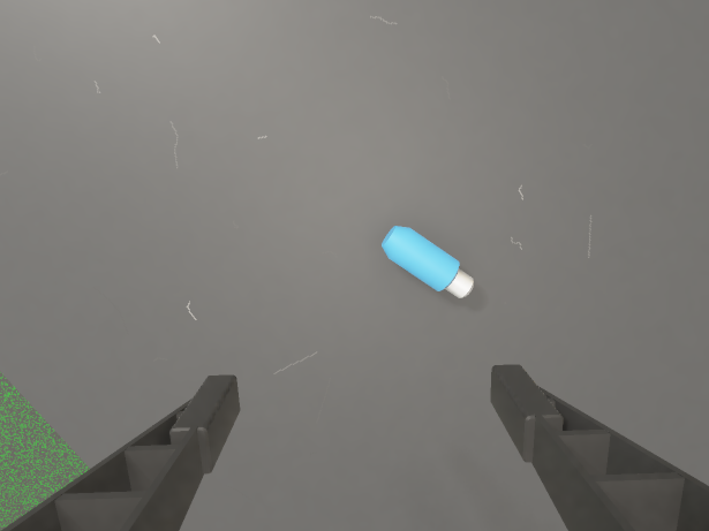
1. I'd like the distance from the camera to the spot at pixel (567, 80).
~22cm
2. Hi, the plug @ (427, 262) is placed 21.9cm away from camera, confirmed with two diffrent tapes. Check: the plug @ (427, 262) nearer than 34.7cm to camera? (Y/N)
Y
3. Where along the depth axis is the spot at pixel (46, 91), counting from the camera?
~21.9cm
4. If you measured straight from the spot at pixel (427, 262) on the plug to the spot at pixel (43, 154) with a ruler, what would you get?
~20.9cm
